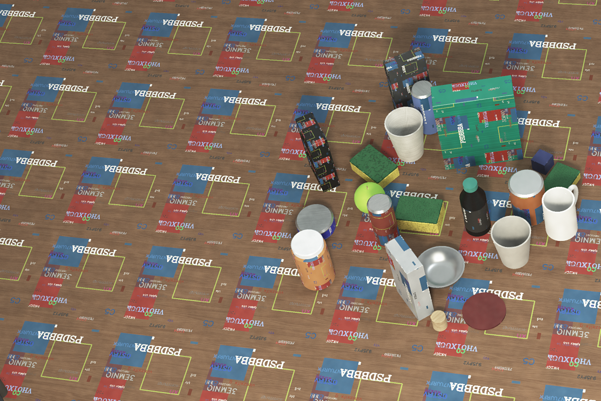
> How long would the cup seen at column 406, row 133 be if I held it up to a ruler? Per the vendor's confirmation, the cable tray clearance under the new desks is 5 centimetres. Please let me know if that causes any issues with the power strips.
12 centimetres.
